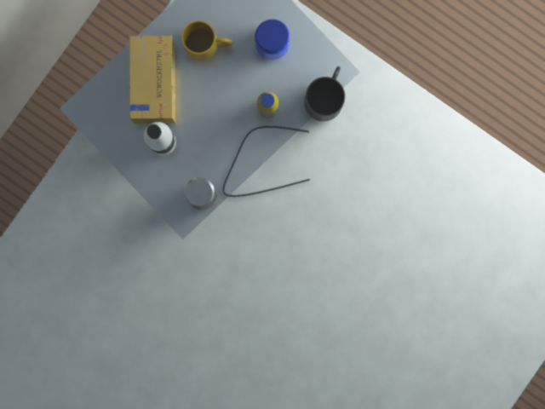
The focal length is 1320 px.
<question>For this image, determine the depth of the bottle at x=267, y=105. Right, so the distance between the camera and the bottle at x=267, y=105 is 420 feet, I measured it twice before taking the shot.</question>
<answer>That 420 feet doesn't fit this picture. I'd estimate 9.4 feet.</answer>
